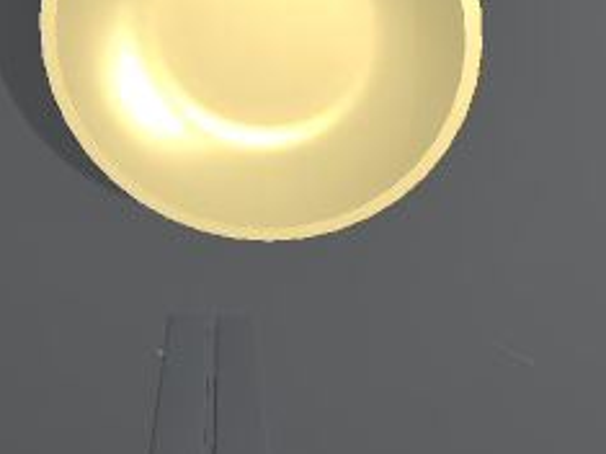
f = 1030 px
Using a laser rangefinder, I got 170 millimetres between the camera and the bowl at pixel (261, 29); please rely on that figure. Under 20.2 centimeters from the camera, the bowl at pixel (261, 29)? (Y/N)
Y.
